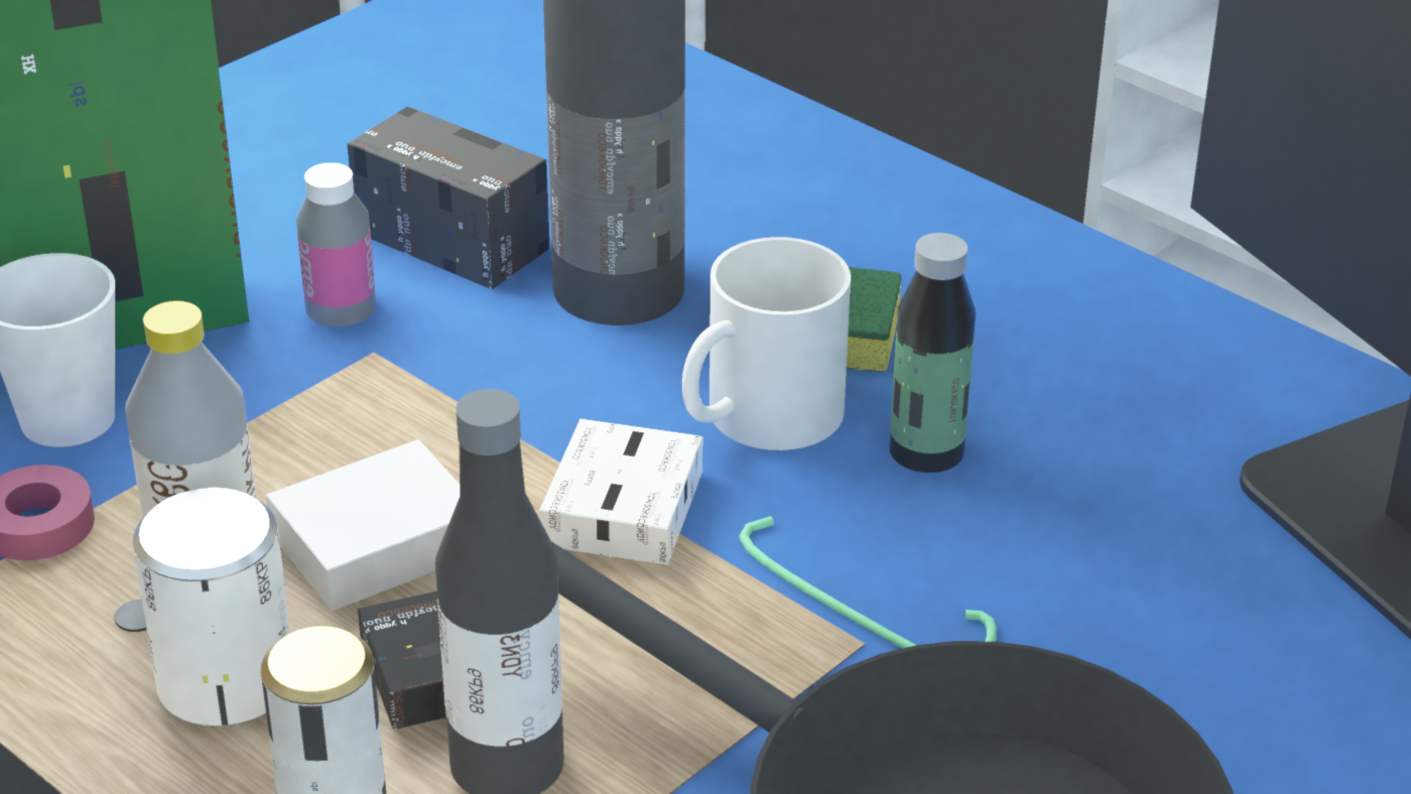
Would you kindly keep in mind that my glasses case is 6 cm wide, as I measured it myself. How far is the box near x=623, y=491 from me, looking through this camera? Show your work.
Actual size: about 8.2 cm
Opposite edges: (552, 480), (690, 501)
Apparent size = sqrt((690 - 552)^2 + (501 - 480)^2) = 140 px
Focal length: about 2540 px
Depth = focal length * actual size / apparent size = 2540 * 8.2 / 140 = 148.8 cm
